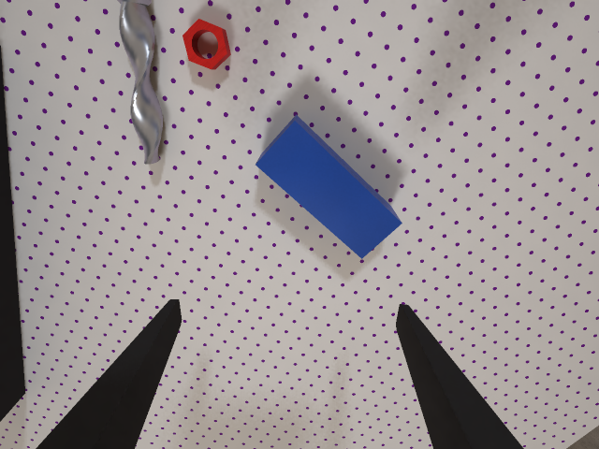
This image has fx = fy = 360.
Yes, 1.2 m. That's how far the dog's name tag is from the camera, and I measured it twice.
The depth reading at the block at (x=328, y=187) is 0.152 m.
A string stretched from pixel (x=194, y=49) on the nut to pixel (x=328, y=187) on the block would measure 0.078 m.
